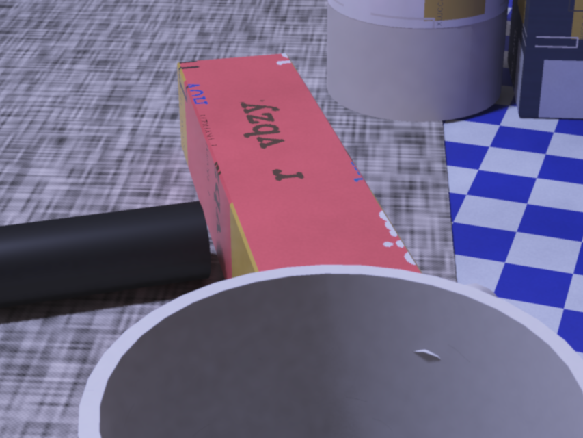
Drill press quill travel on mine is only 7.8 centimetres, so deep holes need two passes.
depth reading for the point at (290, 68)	43.9 centimetres
